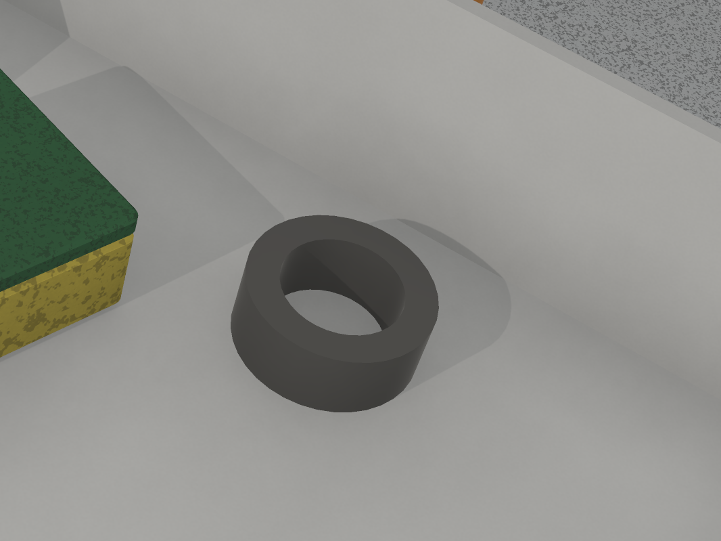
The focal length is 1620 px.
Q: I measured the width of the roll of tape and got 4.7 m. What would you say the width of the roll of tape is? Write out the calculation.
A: 4.7 m can't be right, so I'll go by the picture.
Distance ≈ 39.2 cm
Edges: (240, 286), (427, 342)
Apparent size = √((427 - 240)² + (342 - 286)²) = 195 px
Real size = distance × apparent size / focal length = 39.2 × 195 / 1620 = 4.7 cm
